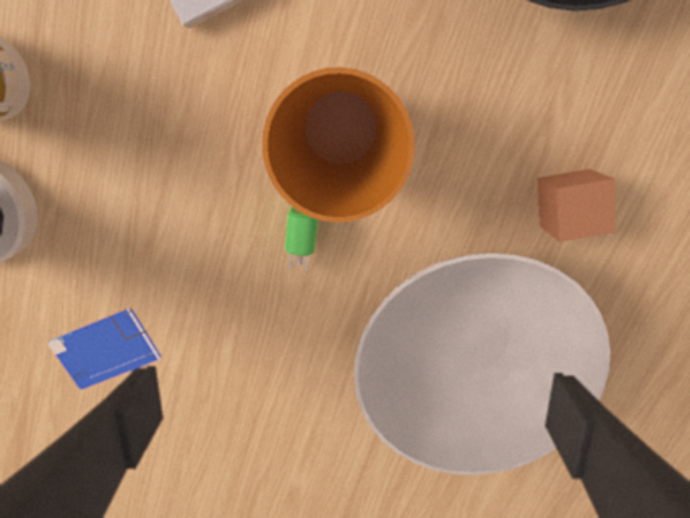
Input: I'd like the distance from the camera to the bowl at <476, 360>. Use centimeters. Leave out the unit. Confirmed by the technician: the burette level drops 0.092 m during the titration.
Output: 45
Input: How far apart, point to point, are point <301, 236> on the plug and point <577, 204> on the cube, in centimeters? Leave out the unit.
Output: 19.9
